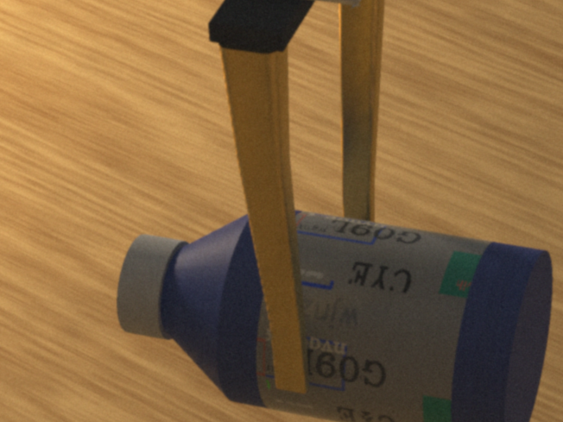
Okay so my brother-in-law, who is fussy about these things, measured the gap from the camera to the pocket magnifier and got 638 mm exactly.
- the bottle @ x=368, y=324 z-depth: 560 mm
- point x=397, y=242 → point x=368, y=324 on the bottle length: 28 mm
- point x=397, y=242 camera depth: 573 mm
